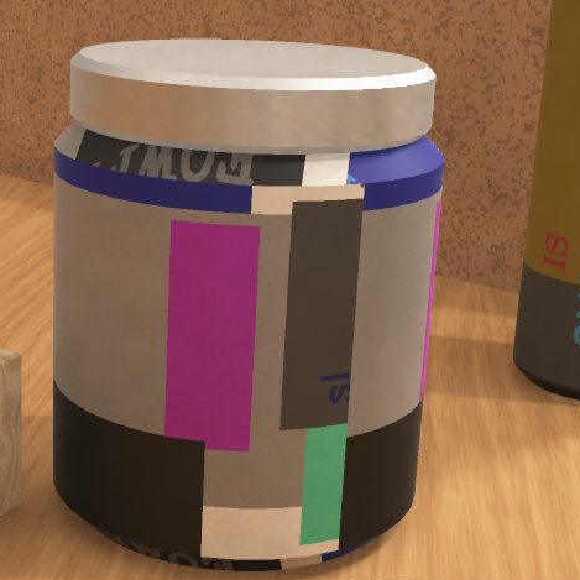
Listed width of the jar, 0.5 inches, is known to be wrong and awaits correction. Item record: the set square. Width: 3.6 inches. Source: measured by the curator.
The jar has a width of 3.3 inches.
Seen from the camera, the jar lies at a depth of 10.1 inches.
